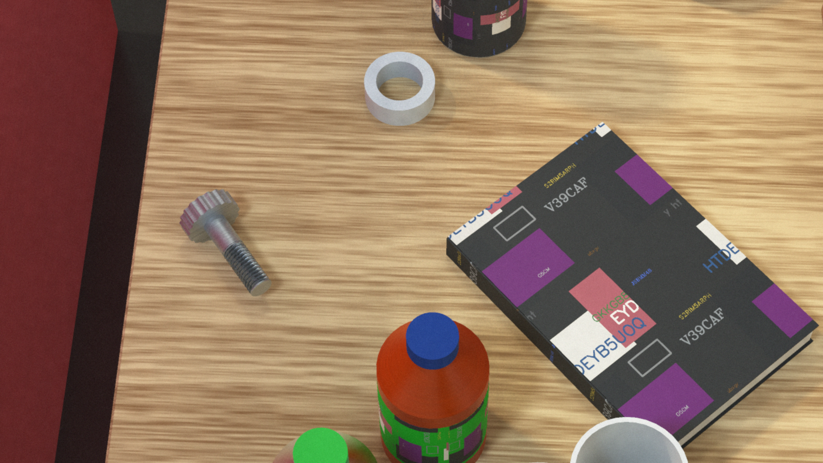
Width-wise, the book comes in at 14.1 centimetres.
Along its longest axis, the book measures 20 centimetres.
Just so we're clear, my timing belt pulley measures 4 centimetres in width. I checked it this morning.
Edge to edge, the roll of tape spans 4.7 centimetres.
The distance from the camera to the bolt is 127.3 centimetres.
